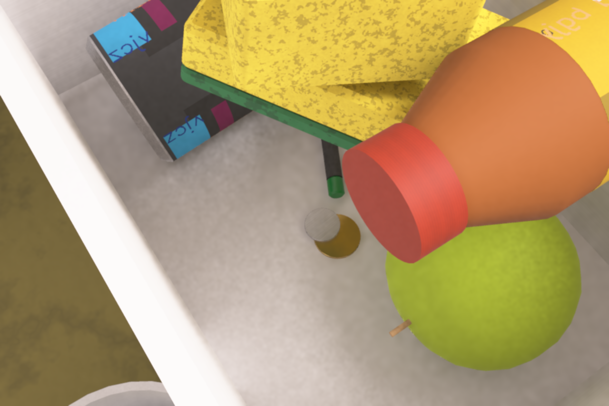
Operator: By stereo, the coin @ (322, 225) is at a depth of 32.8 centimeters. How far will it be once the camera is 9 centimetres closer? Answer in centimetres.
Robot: 23.8 centimetres
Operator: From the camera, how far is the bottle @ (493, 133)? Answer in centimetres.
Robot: 13.3 centimetres
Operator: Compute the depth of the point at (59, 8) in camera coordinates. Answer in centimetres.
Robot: 32 centimetres
